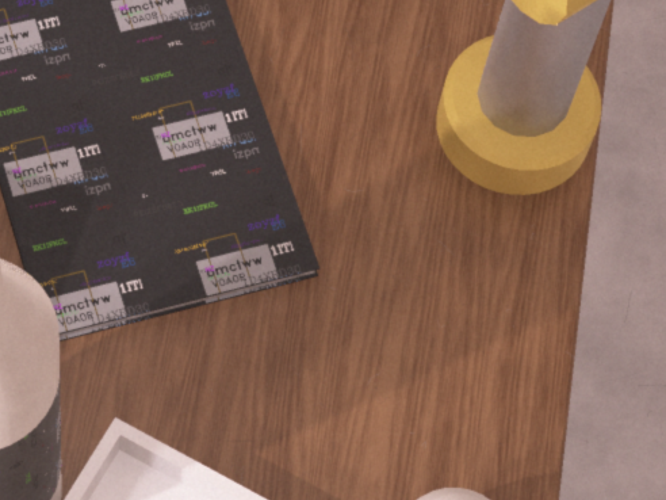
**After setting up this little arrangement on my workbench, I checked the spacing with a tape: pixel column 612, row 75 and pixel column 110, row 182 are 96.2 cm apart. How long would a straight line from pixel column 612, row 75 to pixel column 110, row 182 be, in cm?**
96.2 cm.

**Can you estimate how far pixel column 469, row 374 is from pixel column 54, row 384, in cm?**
~27.2 cm.

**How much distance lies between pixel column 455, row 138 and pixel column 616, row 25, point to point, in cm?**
~92.8 cm.

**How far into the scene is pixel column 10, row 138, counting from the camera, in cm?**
~121.5 cm.

